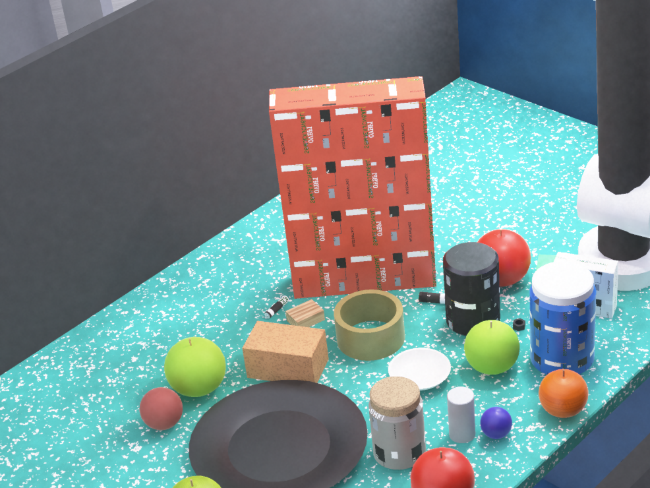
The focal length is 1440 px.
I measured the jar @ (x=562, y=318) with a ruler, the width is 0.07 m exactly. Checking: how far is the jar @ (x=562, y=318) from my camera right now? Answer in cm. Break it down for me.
True span ~ 7.0 cm, as given
Opposite edges: (530, 317), (594, 317)
Apparent span = 594 - 530 = 64 px
Depth = focal length * true span / apparent span = 1440 * 7.0 / 64 = 157.5 cm
